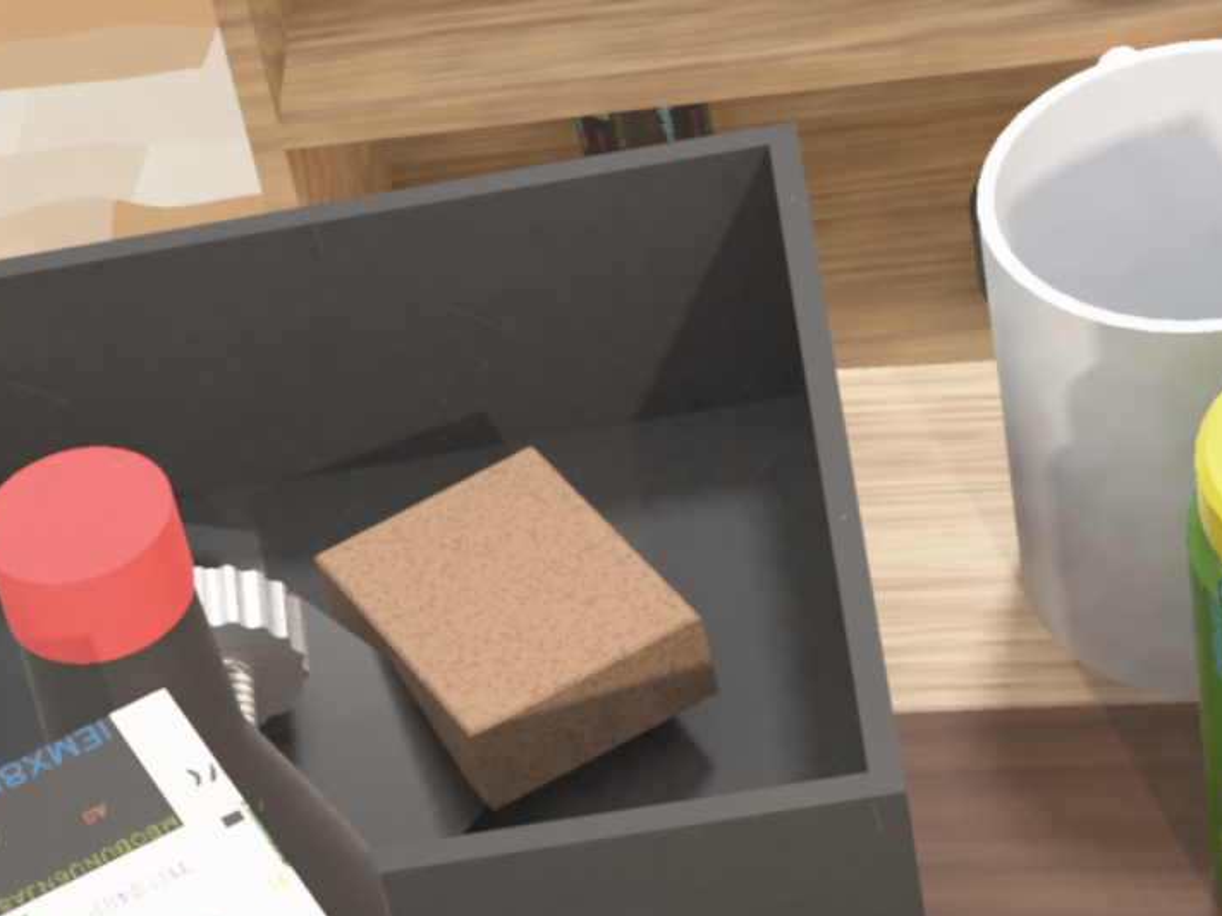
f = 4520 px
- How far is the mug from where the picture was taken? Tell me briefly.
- Somewhere near 95.6 cm.
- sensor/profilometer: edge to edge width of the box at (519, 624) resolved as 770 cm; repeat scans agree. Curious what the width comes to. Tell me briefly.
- That 770 cm doesn't fit this picture. I'd estimate 5.6 cm.
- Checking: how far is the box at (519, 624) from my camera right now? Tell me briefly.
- I'd estimate 93.5 cm.
